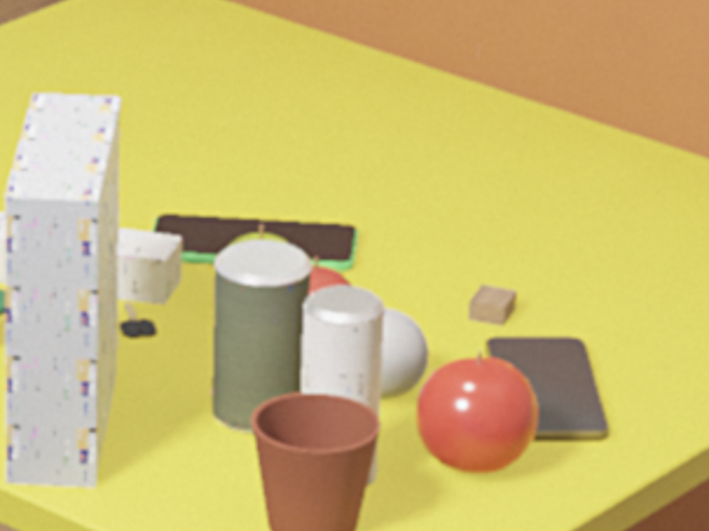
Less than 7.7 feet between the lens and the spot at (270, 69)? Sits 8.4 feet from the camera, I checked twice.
no

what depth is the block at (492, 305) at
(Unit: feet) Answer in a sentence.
That's 7.3 feet.

